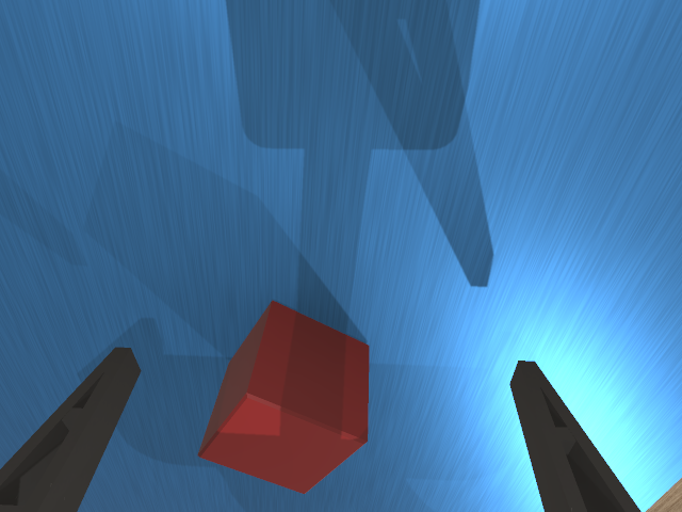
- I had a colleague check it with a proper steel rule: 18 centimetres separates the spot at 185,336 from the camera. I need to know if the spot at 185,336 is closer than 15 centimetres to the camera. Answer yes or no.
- No.
